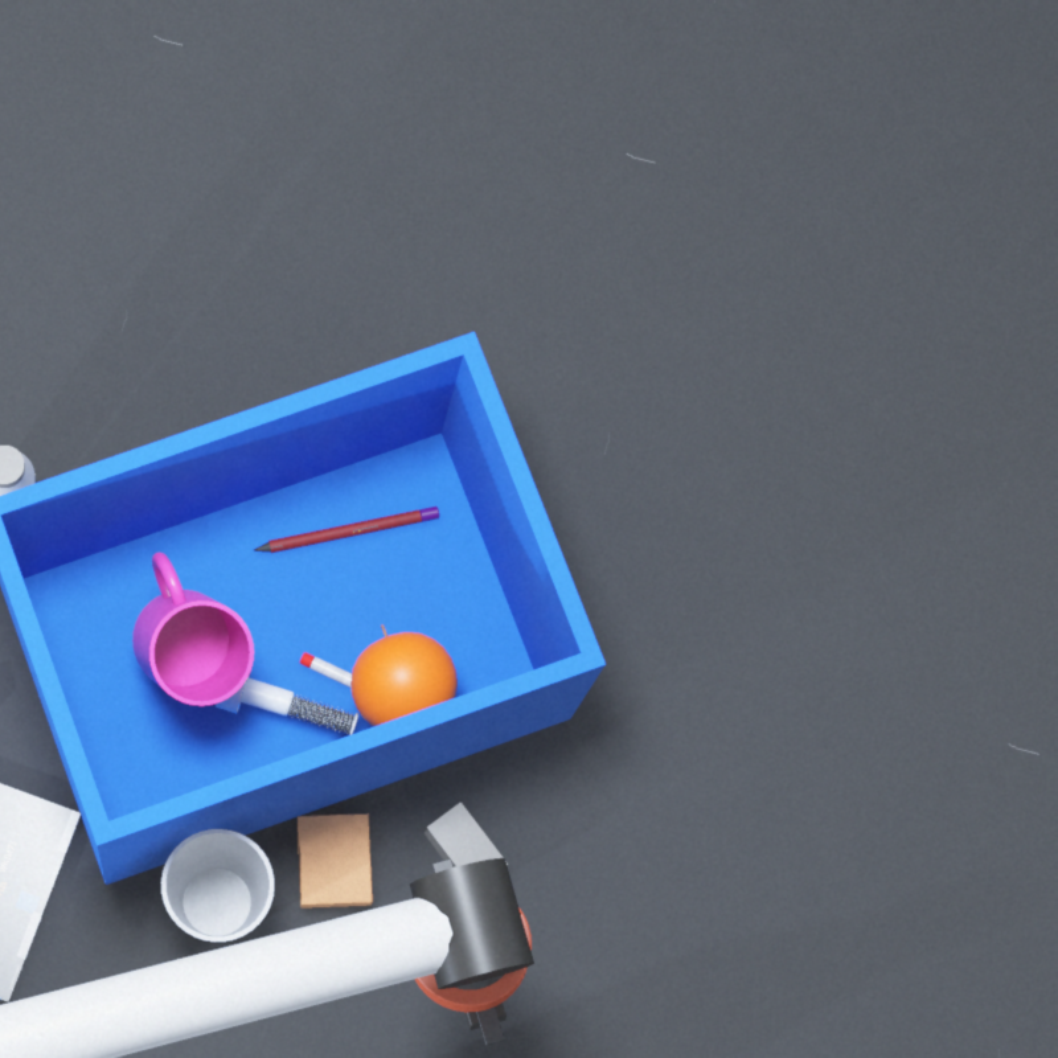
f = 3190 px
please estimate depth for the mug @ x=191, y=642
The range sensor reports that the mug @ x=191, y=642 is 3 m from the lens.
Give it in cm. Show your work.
Distance from the camera ≈ 300.0 cm (your figure)
There's nothing to calculate: the depth is 300.0 cm.
